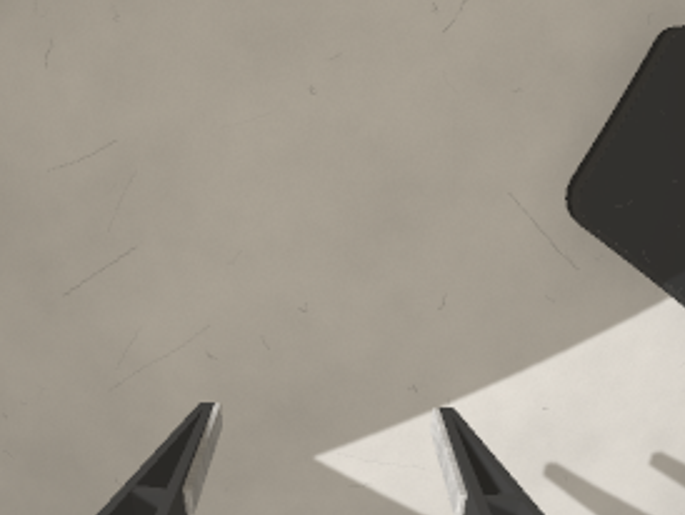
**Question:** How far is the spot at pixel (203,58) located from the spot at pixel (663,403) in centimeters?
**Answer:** Approximately 20 centimetres.

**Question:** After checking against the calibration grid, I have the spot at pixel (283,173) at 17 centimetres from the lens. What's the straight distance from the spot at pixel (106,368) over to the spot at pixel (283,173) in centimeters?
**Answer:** Approximately 9.2 centimetres.

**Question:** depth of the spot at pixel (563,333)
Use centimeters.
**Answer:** Approximately 18.3 centimetres.

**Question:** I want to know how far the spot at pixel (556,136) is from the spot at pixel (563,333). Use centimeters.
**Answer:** Approximately 6.5 centimetres.

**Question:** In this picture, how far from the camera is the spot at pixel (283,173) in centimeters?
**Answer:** 17 centimetres.

